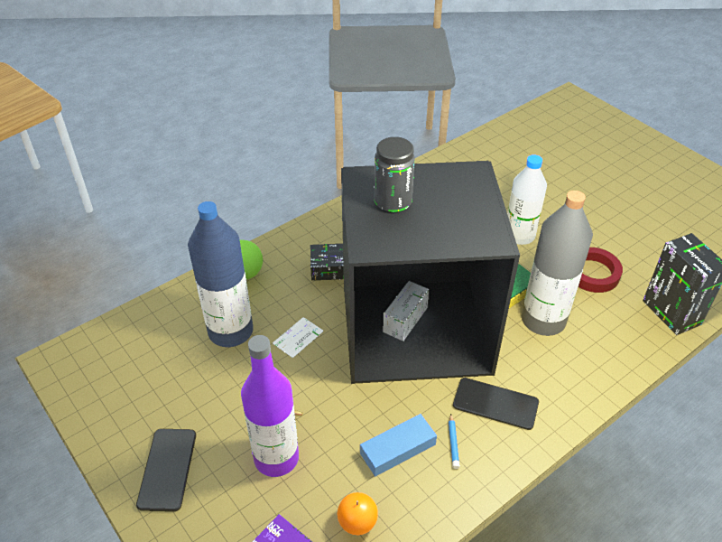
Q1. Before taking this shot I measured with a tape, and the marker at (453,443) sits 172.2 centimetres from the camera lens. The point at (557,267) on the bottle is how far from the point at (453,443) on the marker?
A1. 47.7 centimetres

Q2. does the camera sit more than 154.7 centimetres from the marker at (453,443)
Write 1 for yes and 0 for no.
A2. 1

